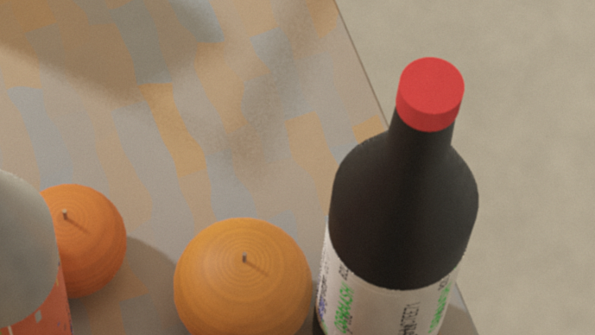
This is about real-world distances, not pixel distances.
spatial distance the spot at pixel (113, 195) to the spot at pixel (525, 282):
37.3 inches
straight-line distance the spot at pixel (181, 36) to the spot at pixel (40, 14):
3.8 inches
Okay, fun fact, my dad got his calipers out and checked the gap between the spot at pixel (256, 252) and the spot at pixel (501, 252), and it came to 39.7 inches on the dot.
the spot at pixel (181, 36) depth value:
44.6 inches
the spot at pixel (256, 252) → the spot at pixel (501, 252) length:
39.7 inches
